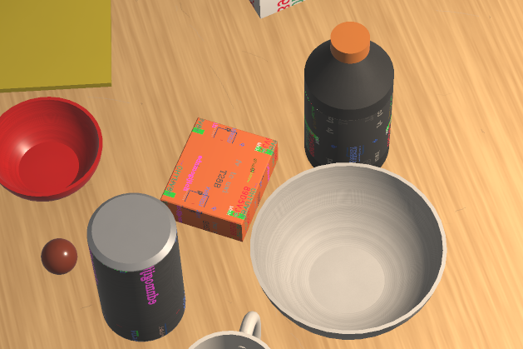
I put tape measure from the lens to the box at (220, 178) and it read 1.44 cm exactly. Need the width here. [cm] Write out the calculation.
1.44 cm can't be right, so I'll go by the picture.
Depth ≈ 143.8 cm
Endpoints: (178, 160), (261, 196)
Size in pixels = √((261 − 178)² + (196 − 160)²) = 90 px
Focal length ≈ 1790 px
Physical size = depth × size in pixels ÷ focal length = 143.8 × 90 ÷ 1790 = 7.2 cm
